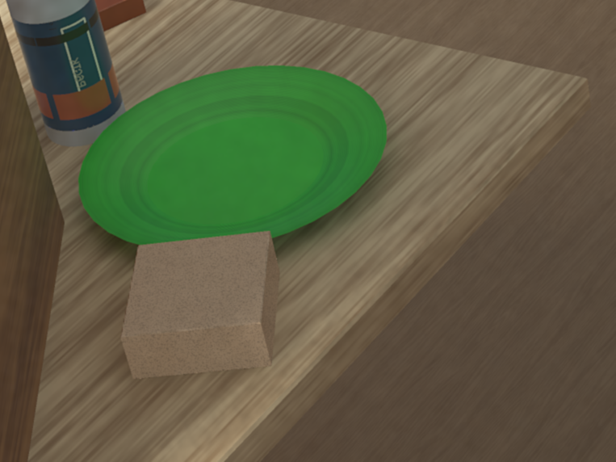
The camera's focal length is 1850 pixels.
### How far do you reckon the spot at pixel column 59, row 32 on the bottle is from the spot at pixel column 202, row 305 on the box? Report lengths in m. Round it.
0.3 m

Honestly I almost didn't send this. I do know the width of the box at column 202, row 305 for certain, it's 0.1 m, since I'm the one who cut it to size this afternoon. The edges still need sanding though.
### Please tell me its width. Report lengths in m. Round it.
0.1 m

